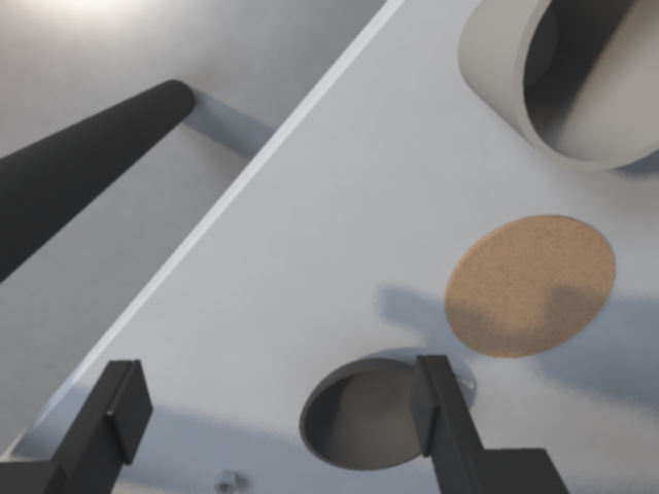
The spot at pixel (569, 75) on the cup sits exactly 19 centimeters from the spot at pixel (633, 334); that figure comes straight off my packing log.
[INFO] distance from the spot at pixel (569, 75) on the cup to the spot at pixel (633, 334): 19 centimeters
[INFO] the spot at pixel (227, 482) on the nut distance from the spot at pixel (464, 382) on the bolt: 18.3 centimeters
